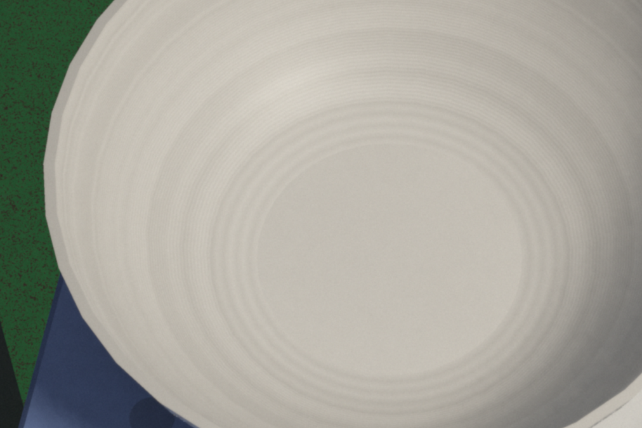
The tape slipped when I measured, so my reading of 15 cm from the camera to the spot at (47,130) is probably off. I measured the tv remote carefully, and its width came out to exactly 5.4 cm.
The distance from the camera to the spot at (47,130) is 180.1 cm.
